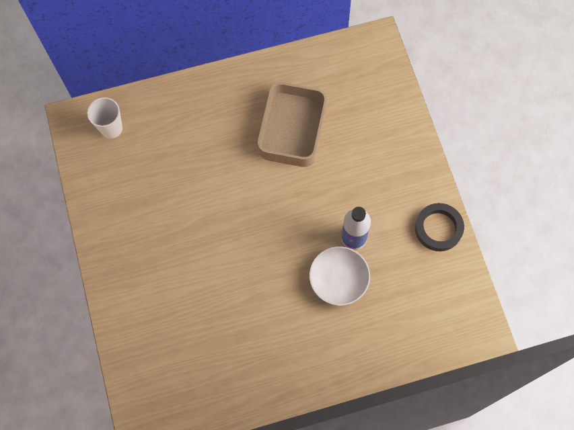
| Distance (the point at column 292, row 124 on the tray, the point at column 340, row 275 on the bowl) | 39 centimetres |
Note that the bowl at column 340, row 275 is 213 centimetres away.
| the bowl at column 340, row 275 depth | 213 centimetres |
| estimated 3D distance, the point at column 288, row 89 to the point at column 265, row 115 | 11 centimetres |
